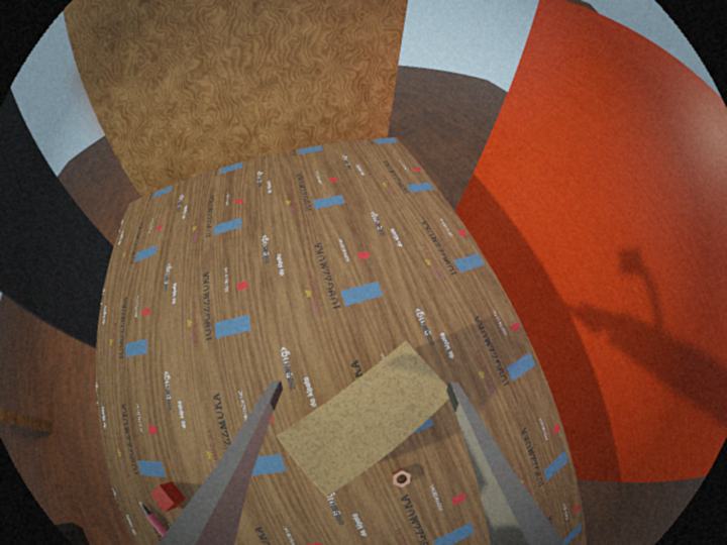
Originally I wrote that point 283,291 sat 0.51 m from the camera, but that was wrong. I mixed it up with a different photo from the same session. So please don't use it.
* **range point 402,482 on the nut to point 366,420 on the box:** 0.1 m
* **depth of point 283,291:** 0.27 m
